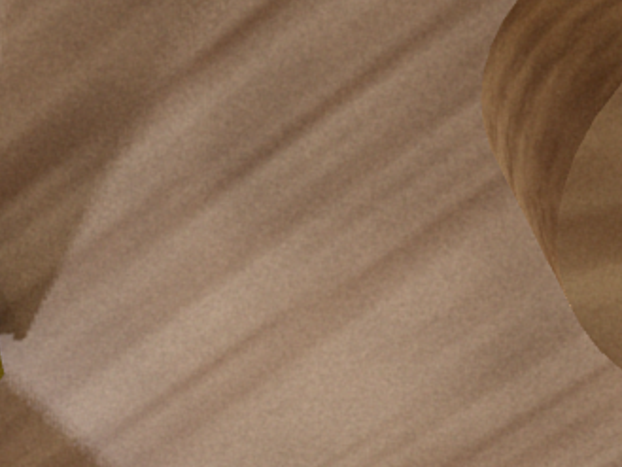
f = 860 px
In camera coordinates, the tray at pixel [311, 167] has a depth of 0.1 metres.
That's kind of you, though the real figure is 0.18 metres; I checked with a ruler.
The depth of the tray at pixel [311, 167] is 0.18 metres.
